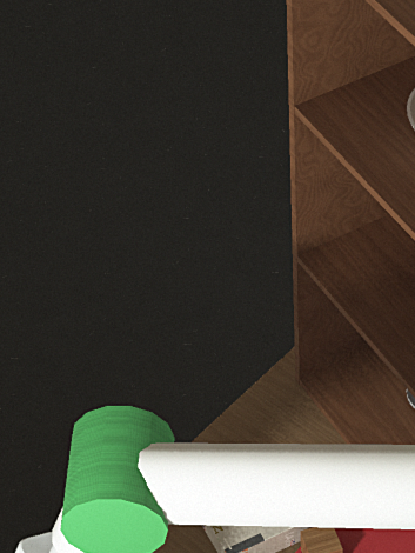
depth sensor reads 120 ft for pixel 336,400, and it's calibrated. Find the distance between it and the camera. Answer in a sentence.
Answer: About 5.3 ft, going by the photo. Is 120 ft a typo?
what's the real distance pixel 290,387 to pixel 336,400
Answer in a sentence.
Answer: It comes to 0.2 ft.
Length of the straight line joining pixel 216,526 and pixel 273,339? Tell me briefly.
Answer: 3.6 ft or so.
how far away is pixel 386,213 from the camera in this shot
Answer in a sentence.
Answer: It's 5 ft away.
